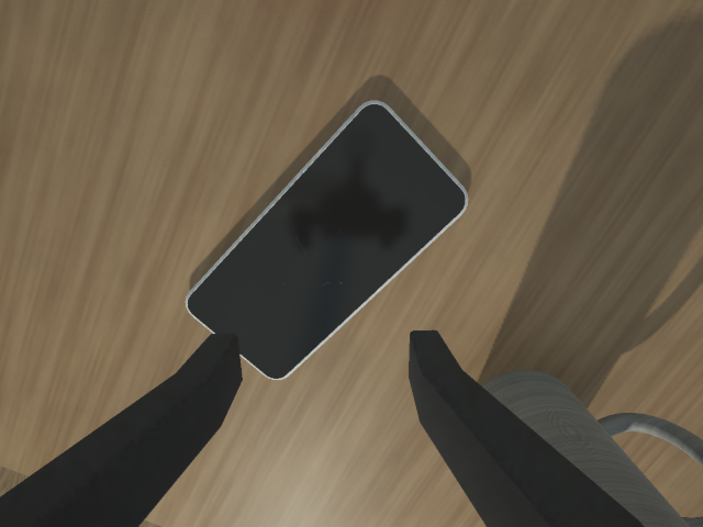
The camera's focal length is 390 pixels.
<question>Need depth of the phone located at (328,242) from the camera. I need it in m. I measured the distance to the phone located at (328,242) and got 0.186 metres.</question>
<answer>0.186 metres</answer>
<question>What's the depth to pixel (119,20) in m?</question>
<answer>about 0.168 metres</answer>
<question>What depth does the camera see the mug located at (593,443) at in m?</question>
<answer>about 0.159 metres</answer>
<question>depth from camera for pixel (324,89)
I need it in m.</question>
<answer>about 0.174 metres</answer>
